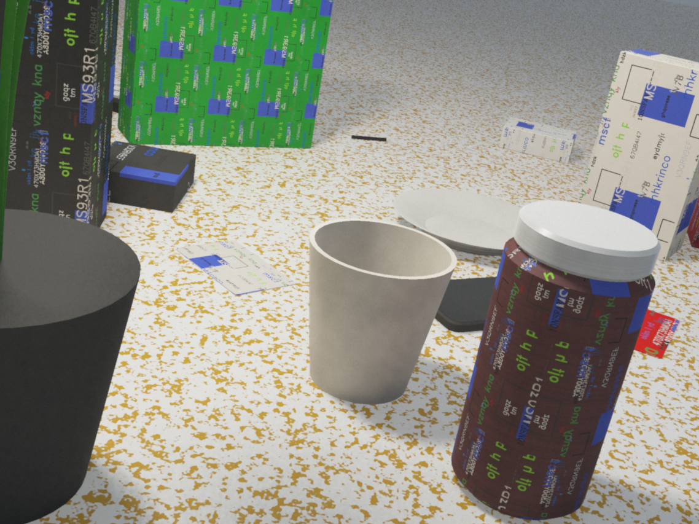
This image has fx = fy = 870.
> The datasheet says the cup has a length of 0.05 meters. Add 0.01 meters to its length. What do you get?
It works out to 0.06 meters.
